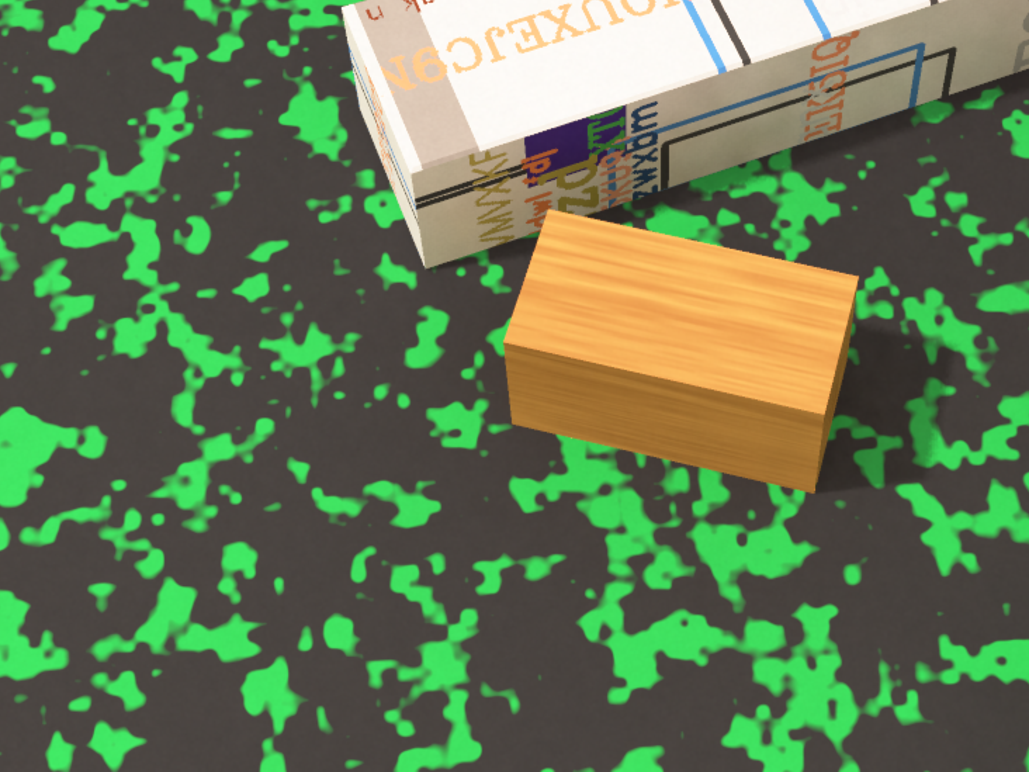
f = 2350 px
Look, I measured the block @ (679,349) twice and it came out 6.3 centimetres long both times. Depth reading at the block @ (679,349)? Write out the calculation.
True size ≈ 6.3 cm (your figure)
Edges: (513, 310), (839, 385)
Size in the image = sqrt((839 - 513)^2 + (385 - 310)^2) = 335 px
Depth = focal length * true size / size in the image = 2350 * 6.3 / 335 = 44.2 cm
